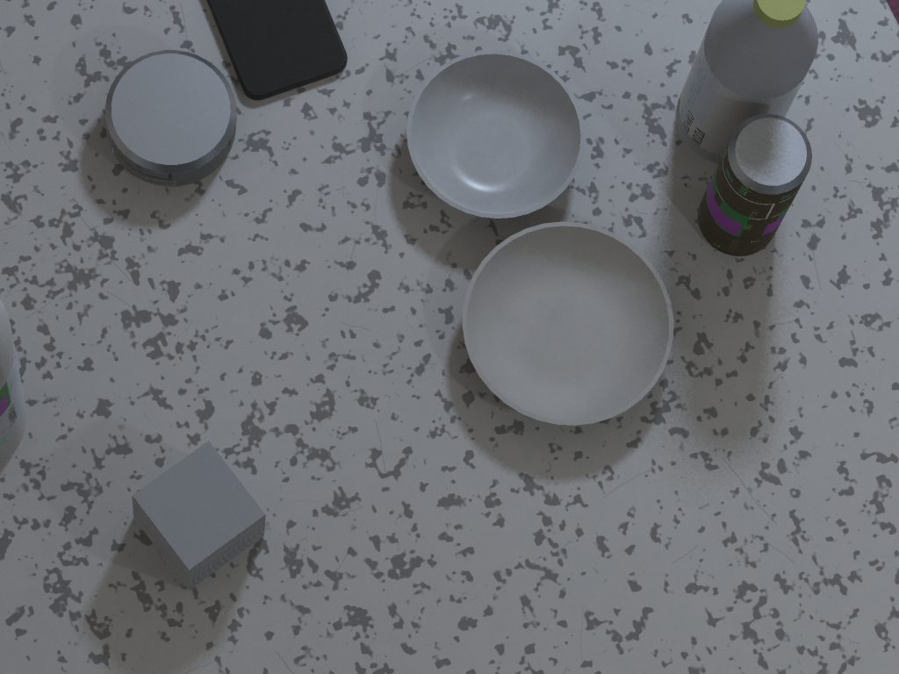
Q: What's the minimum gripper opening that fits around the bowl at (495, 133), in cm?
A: 12 cm
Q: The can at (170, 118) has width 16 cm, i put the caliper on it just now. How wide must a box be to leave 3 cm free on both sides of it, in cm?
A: 22 cm
